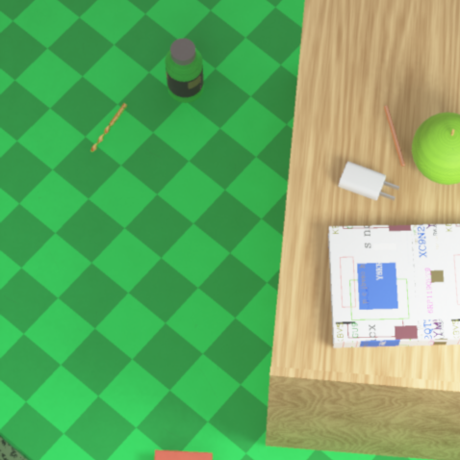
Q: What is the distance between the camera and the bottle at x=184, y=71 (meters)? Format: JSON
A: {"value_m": 1.93}
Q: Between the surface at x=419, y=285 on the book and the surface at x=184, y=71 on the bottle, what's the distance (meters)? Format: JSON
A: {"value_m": 0.5}
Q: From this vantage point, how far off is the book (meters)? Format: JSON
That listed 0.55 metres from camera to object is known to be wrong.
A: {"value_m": 1.6}
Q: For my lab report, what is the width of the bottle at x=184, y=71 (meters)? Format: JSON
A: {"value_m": 0.04}
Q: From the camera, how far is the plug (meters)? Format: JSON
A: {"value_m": 1.64}
